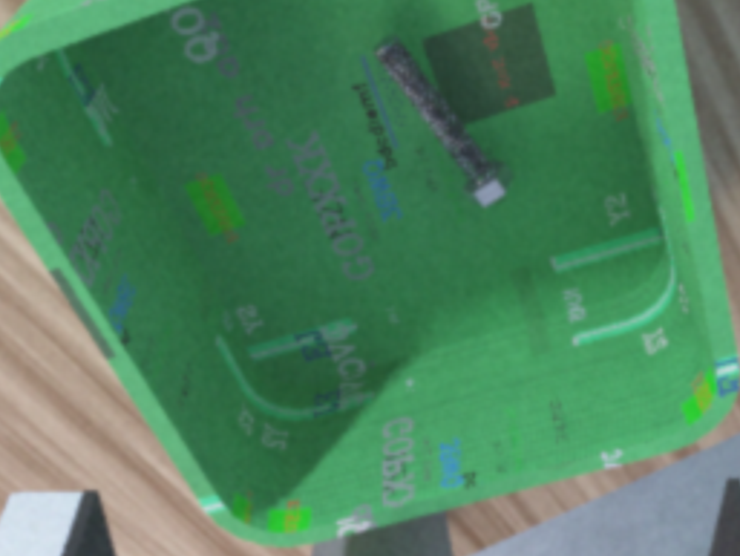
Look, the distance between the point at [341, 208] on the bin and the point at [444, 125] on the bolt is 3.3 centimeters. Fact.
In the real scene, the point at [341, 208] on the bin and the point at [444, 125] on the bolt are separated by 3.3 centimeters, point to point.
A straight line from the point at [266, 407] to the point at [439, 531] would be 5.8 centimeters long.
